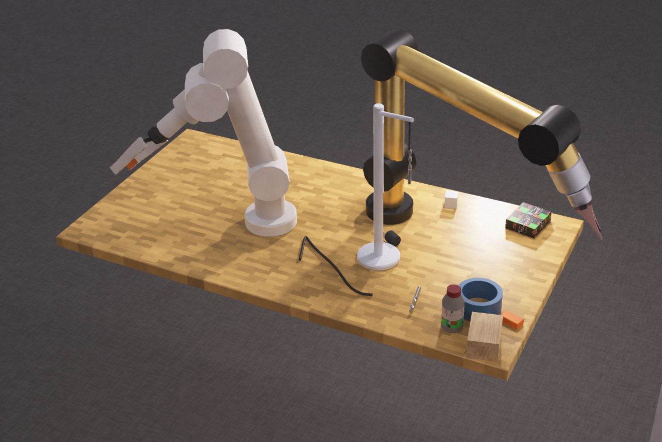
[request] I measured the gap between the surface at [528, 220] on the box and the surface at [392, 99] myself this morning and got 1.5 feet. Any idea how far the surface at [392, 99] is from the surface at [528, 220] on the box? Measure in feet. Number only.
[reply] 1.5
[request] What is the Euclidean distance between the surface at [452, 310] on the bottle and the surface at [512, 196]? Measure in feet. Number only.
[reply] 7.1
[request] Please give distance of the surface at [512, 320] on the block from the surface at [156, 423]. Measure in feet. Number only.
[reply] 4.8
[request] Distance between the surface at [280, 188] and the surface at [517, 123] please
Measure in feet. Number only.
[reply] 2.1
